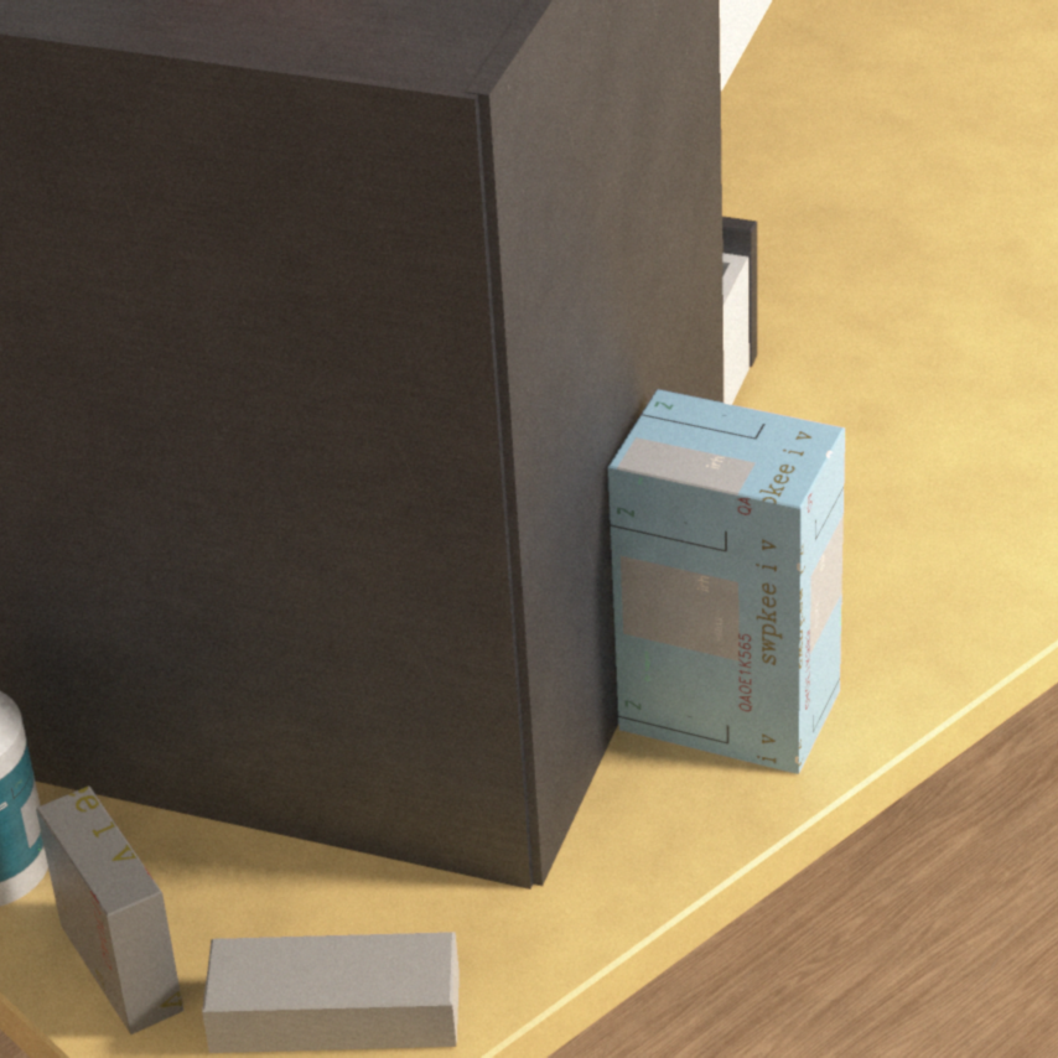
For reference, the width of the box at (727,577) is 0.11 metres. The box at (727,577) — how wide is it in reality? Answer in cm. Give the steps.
True size ≈ 11.0 cm (given)
Answer: 11.0 cm
